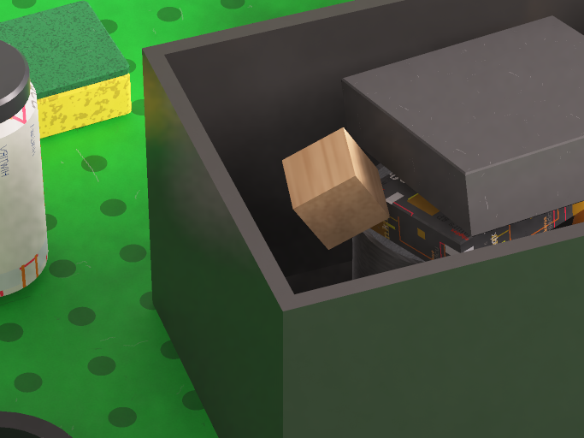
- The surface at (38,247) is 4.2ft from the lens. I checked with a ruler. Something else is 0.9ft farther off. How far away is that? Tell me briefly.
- That would be 5.1ft.
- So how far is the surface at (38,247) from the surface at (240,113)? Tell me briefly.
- Straight line: 0.4ft.
